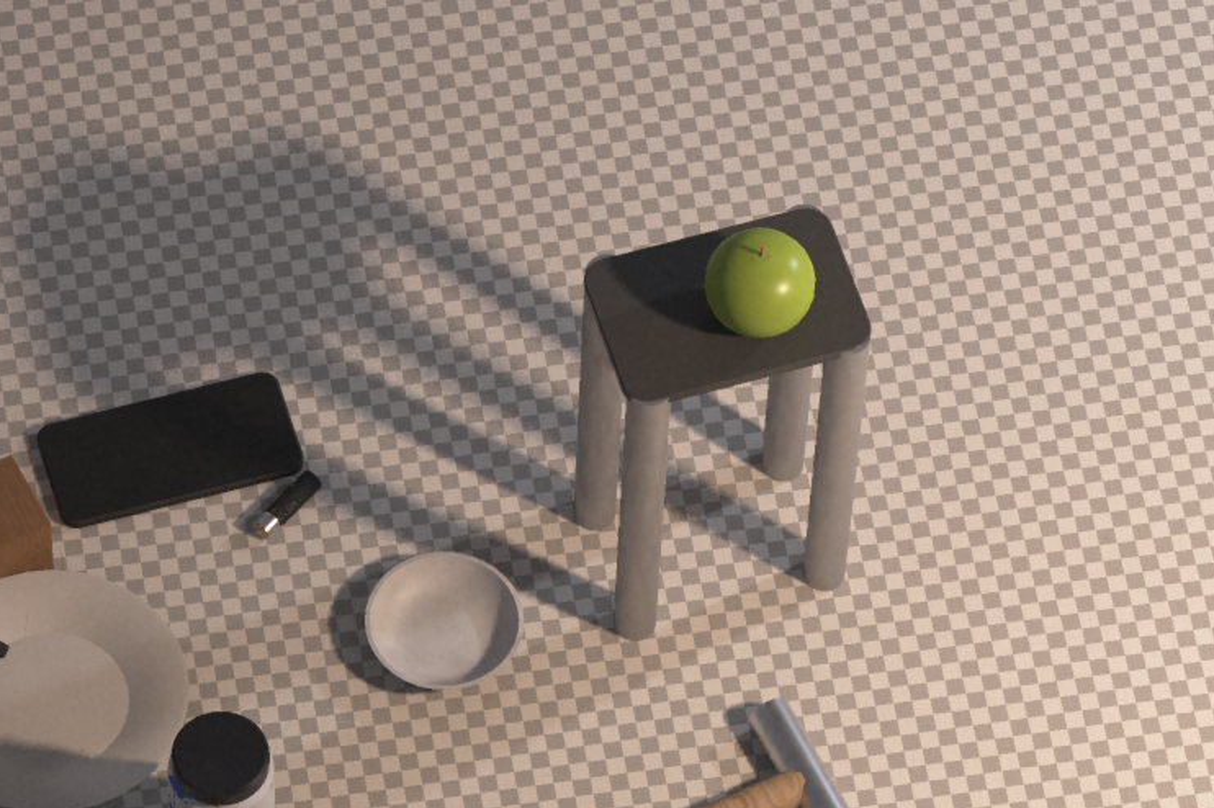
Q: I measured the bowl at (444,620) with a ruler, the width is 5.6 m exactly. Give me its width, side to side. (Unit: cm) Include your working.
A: 5.6 m can't be right, so I'll go by the picture.
Distance ≈ 491.0 cm
Edge pixels: (365, 620), (522, 620)
Apparent size = 522 - 365 = 157 px
Focal length ≈ 8030 px
Physical size = distance · apparent size / focal length = 491.0 · 157 / 8030 = 9.6 cm
